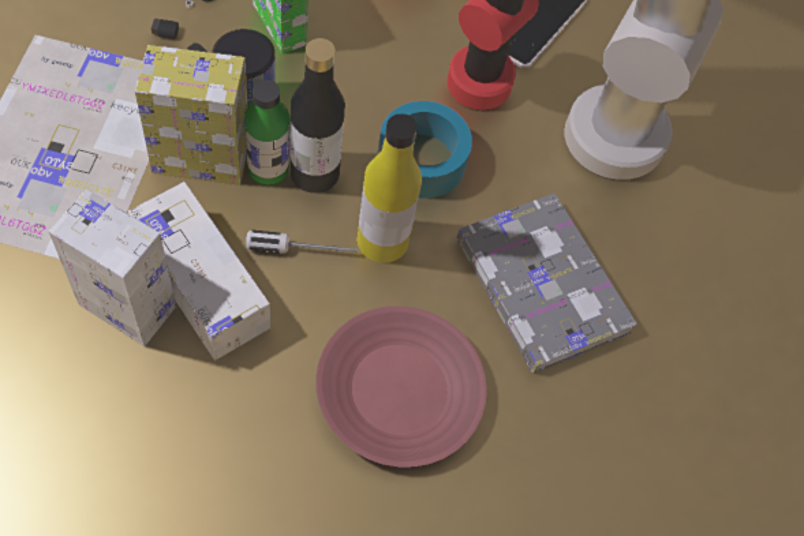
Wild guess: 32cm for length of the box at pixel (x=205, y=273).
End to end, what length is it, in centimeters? 19cm
